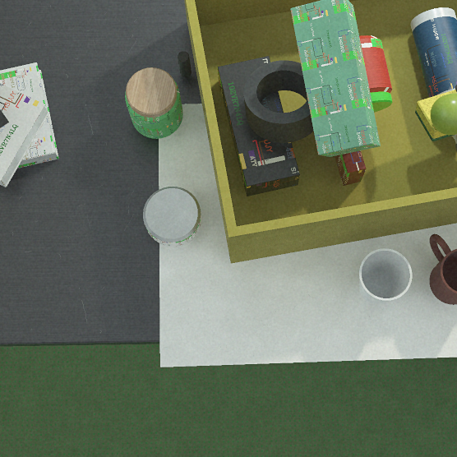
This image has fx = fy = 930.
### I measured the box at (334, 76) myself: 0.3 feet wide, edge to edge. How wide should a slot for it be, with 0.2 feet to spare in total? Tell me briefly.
It works out to 0.5 feet.

